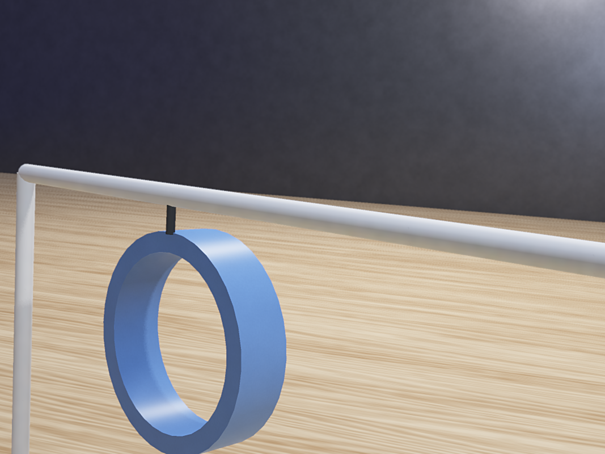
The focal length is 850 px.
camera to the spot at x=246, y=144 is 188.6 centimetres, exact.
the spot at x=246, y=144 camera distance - 188.6 centimetres
